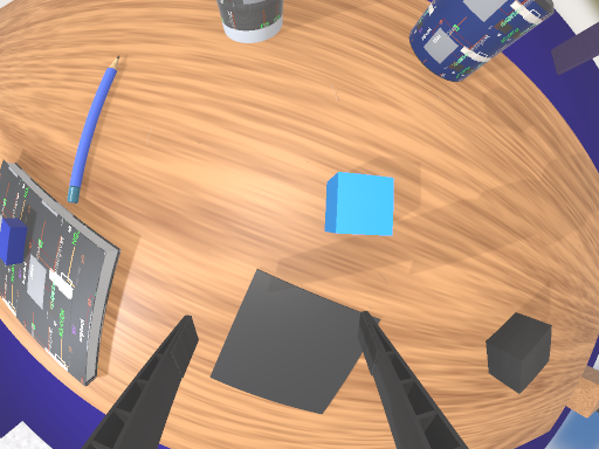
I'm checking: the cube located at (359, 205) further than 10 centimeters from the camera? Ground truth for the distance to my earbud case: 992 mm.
yep
